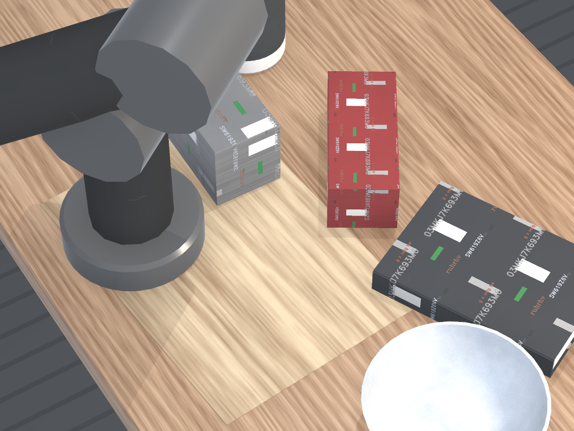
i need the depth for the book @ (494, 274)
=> I'd estimate 1.56 meters.
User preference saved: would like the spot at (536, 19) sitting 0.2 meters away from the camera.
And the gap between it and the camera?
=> Depth: 2.88 meters.
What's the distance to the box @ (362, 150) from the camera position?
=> Close to 1.61 meters.
